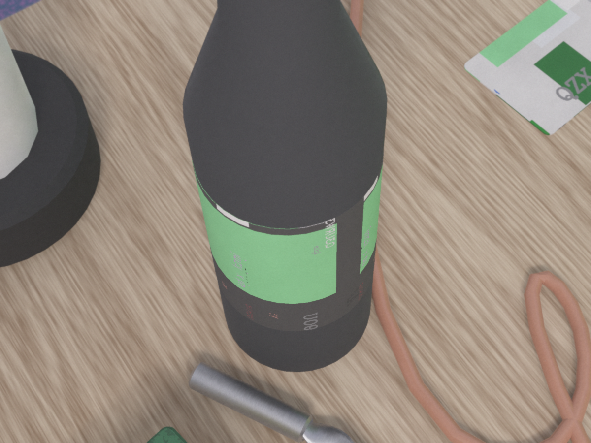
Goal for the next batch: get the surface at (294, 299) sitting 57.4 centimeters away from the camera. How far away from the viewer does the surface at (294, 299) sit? About 34.7 centimeters
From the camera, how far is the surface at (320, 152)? About 27.9 centimeters
